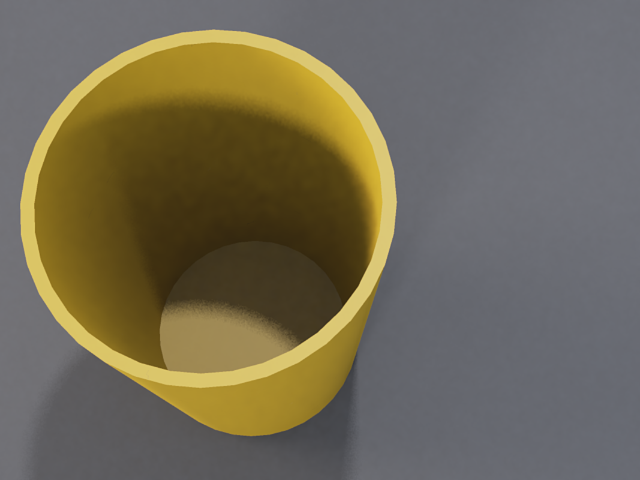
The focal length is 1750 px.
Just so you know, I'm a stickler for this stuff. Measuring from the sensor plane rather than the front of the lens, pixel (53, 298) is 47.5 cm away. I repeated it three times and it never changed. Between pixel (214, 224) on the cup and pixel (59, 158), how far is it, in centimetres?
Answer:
It comes to 11.3 cm.
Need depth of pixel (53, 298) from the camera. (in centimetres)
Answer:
I'll go with the given 47.5 cm.
